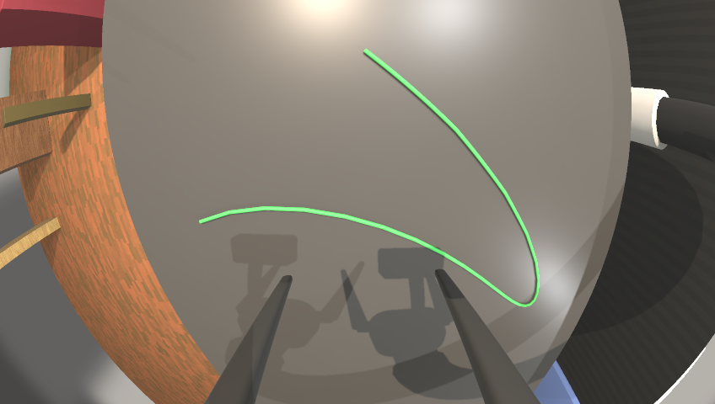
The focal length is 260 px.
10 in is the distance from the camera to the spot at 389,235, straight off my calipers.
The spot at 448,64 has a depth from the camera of 8 in.
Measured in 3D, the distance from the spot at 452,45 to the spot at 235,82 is 8 in.
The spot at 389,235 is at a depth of 10 in.
